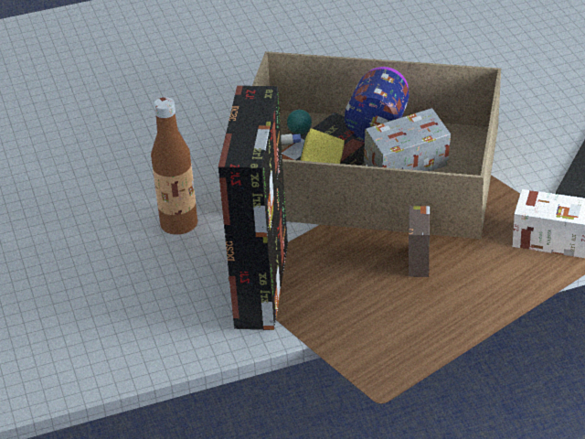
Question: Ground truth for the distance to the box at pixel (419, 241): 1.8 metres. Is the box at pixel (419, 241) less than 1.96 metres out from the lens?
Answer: yes

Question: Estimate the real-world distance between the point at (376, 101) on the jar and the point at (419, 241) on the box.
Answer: approx. 0.22 metres

